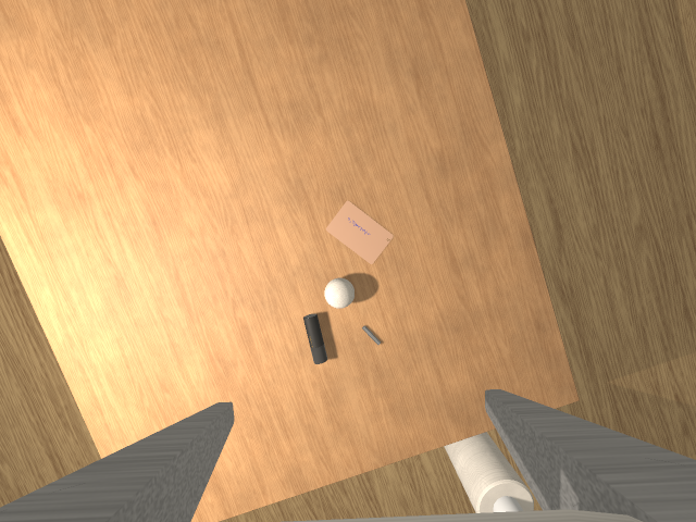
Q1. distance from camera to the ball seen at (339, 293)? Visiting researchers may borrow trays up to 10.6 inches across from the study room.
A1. Roughly 15.7 inches from the viewpoint.

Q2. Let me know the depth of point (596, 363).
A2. It's about 47.3 inches away.

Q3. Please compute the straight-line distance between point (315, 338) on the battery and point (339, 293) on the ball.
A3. I get 3.2 inches.

